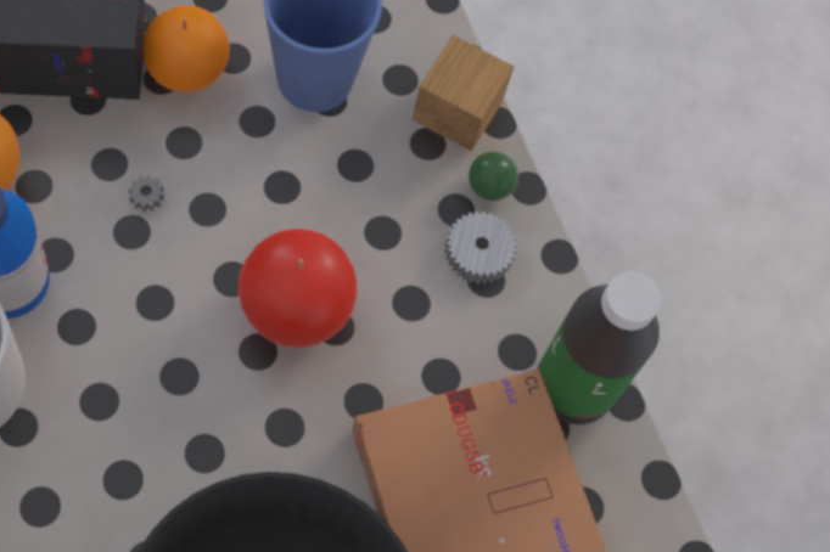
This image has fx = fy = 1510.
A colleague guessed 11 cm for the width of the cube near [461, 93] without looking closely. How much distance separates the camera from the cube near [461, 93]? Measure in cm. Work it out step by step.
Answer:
Real size ~ 5.2 cm
Edges: (427, 74), (496, 110)
Size in the image = sqrt((496 - 427)**2 + (110 - 74)**2) = 78 px
Distance = focal length * real size / size in the image = 1510 * 5.2 / 78 = 100.7 cm
